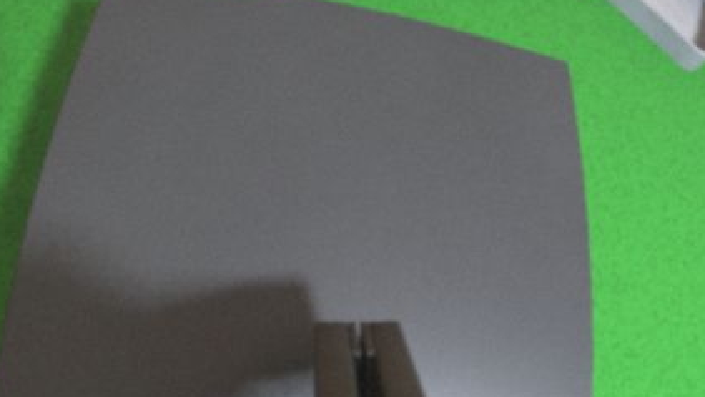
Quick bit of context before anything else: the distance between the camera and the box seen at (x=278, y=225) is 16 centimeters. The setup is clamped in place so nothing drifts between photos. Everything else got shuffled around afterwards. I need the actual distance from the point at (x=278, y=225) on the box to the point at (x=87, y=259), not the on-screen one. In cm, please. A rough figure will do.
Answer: 6 centimeters.
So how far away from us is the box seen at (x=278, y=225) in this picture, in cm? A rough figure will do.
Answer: 16 centimeters.
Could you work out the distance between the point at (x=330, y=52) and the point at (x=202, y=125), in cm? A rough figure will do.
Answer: 5 centimeters.
